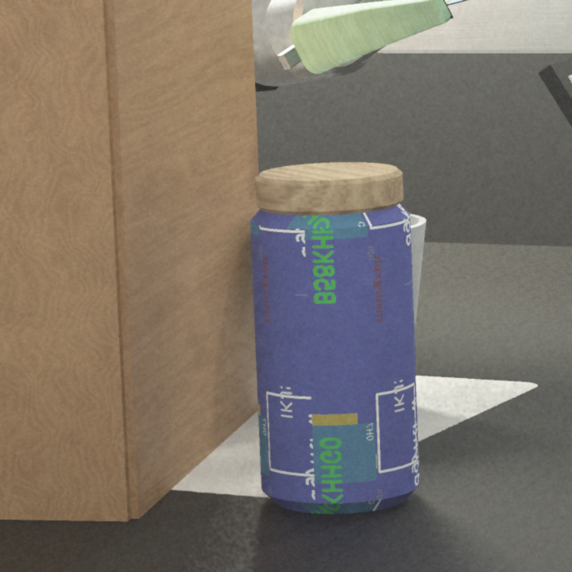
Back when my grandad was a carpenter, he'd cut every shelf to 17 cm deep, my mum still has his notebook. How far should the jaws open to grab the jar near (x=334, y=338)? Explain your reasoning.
Distance from the camera ≈ 145.5 cm
Edge pixels: (255, 341), (414, 335)
Size in the image = √((414 - 255)² + (341 - 335)²) = 159 px
Focal length ≈ 3380 px
True size = distance from the camera × size in the image / focal length = 145.5 × 159 / 3380 = 6.8 cm
